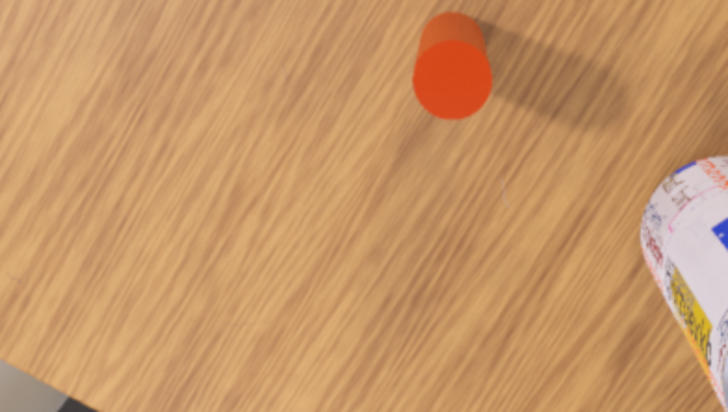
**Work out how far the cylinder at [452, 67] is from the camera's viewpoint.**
11.9 inches

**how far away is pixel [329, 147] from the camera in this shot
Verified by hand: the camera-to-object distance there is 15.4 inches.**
15.4 inches

